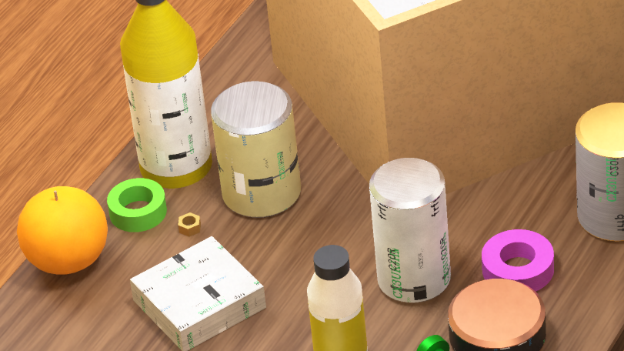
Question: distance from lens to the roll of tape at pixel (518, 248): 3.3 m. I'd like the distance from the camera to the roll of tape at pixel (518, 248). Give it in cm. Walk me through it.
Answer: Depth = 330.0 cm (given)
There's nothing to calculate: the depth is 330.0 cm.
